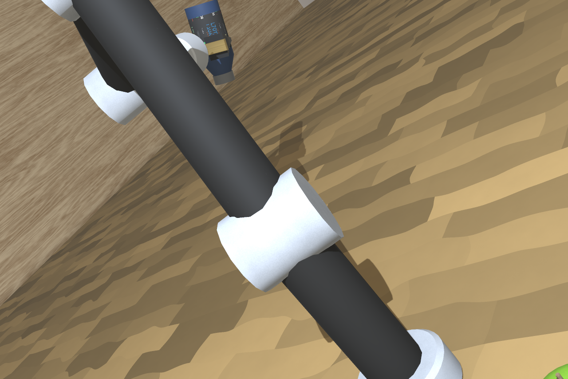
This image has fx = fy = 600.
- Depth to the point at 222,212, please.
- about 142.8cm
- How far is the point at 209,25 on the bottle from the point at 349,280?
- about 49.5cm
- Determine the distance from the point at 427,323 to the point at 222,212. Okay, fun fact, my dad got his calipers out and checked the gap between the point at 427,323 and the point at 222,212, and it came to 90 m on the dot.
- That 90 m doesn't fit this picture. I'd estimate 90cm.
